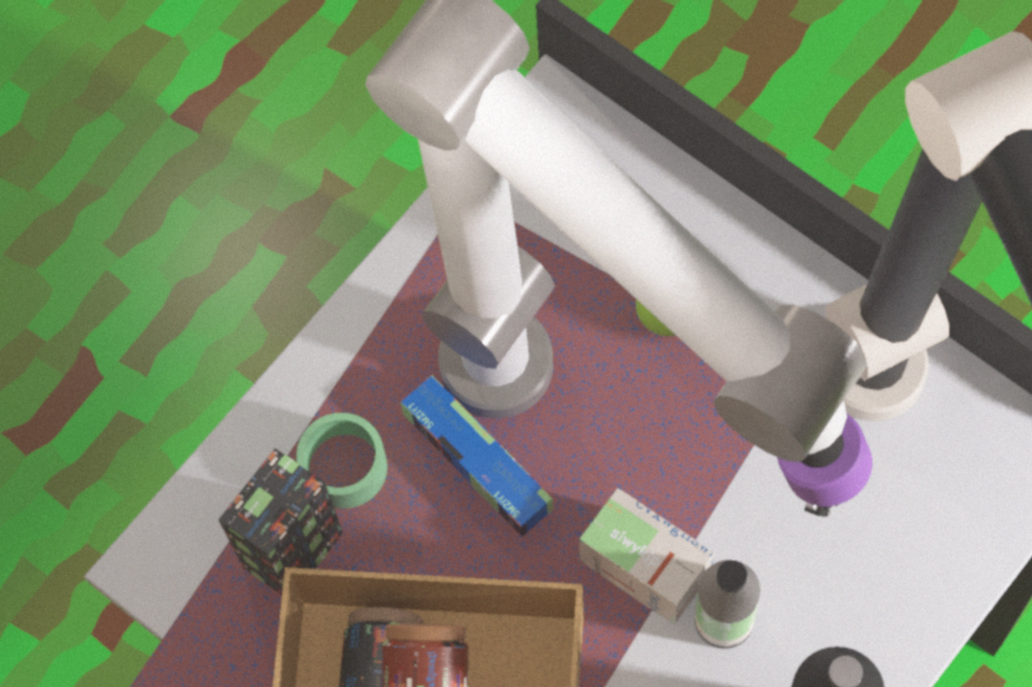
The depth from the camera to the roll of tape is 2.6 meters.
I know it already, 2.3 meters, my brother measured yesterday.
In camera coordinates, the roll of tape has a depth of 2.3 meters.
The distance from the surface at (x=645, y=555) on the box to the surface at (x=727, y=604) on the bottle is 0.11 meters.
